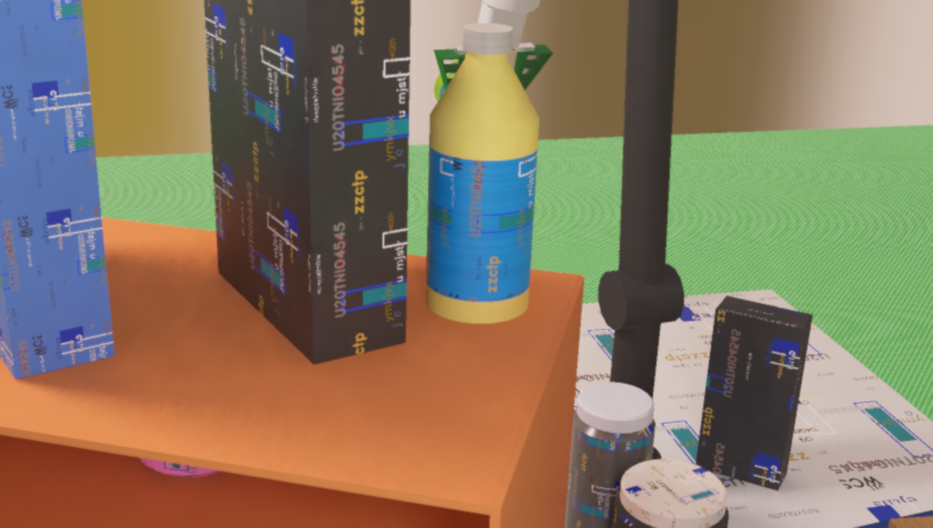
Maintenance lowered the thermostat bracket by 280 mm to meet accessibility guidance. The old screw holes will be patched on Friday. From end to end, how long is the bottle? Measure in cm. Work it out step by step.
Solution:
Depth ~ 70.7 cm
Edges: (479, 323), (486, 24)
Size in the image = sqrt((486 - 479)**2 + (323 - 24)**2) = 299 px
Focal length ~ 1150 px
Actual size = depth * size in the image / focal length = 70.7 * 299 / 1150 = 18.4 cm
